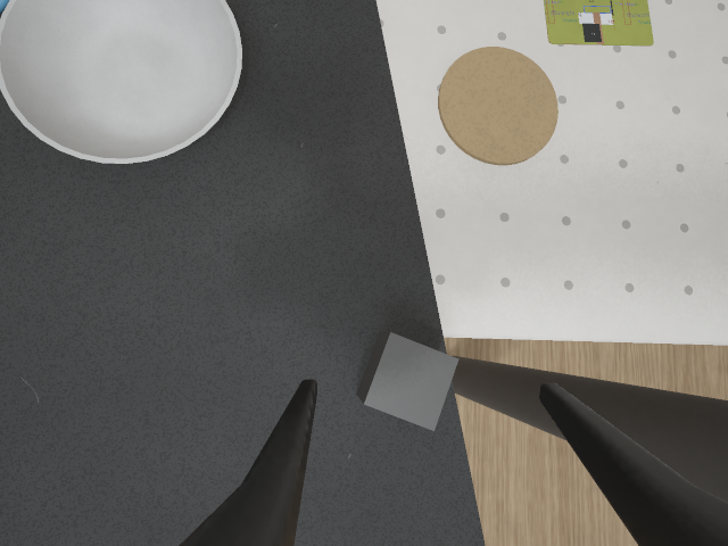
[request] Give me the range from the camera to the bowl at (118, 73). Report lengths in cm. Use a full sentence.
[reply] The camera sees the bowl at (118, 73) at a depth of 28.9cm.
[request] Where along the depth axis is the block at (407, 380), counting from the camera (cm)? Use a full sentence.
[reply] The block at (407, 380) sits 24.7cm from the camera.
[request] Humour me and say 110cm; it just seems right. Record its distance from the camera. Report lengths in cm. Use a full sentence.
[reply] Seen from the camera, the block at (407, 380) lies at a depth of 24.7cm.
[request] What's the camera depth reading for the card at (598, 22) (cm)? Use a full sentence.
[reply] The z-distance from the camera to the card at (598, 22) is 34.2cm.
